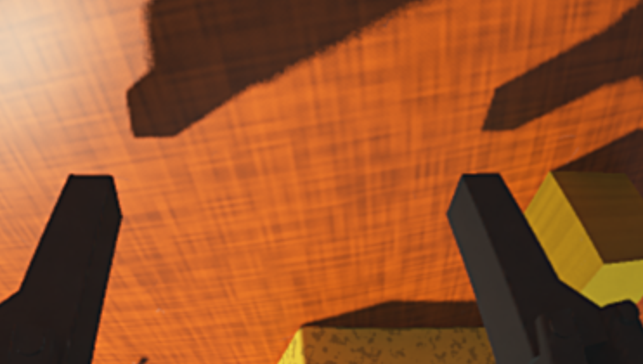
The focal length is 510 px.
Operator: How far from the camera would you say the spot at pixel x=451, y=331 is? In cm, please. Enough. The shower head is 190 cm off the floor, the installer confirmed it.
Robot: About 18.6 cm.
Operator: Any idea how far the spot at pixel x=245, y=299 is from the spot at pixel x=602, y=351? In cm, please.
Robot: About 10.9 cm.
